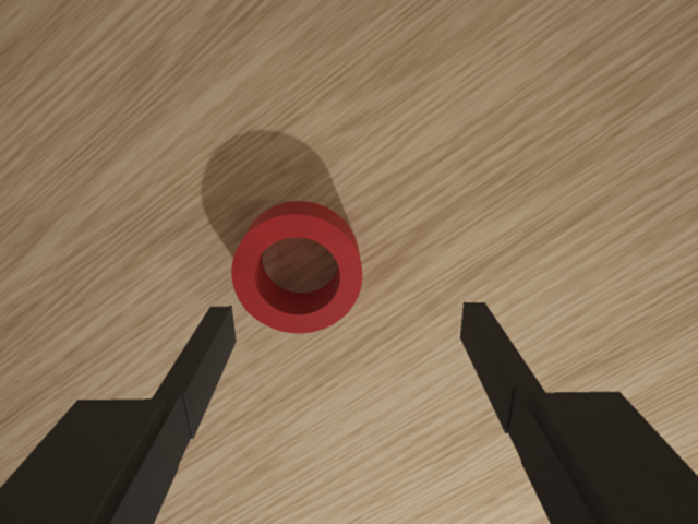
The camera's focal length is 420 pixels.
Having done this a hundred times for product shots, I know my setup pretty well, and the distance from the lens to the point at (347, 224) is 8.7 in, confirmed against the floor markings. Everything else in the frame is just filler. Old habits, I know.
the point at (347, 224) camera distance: 8.7 in
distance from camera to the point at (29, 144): 7.9 in
